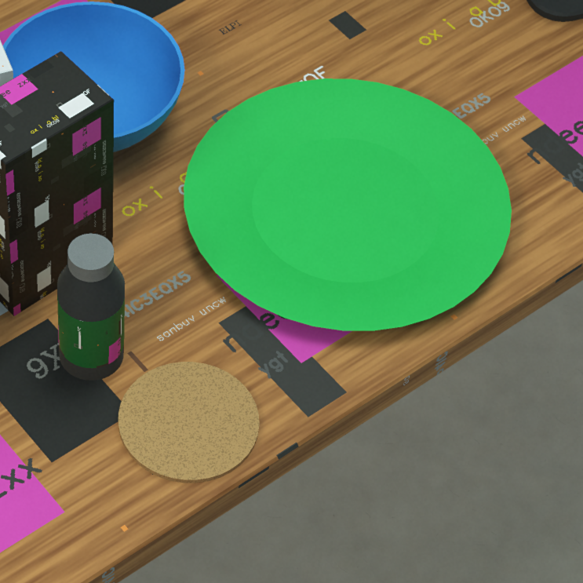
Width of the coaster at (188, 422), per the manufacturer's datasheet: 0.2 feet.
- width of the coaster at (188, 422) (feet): 0.2
